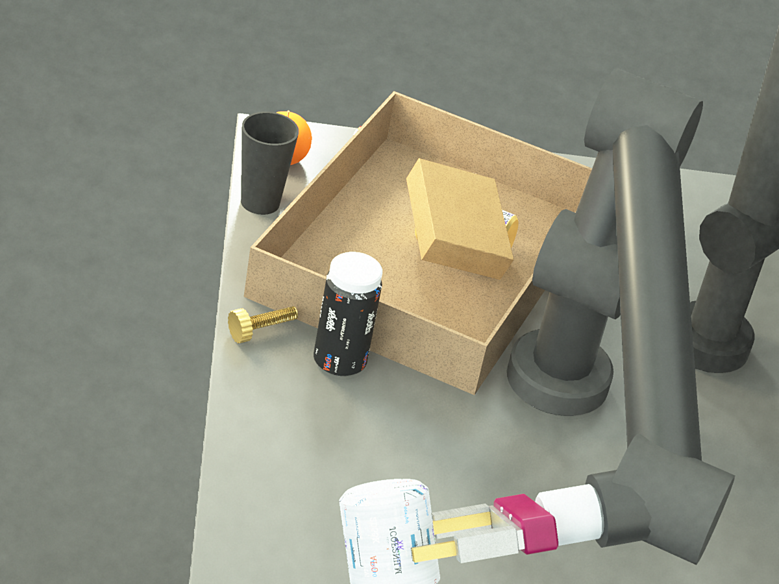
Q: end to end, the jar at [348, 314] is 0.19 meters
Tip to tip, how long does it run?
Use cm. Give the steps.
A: Real span ≈ 19.0 cm (your figure)
There's nothing to calculate: the length is 19.0 cm.
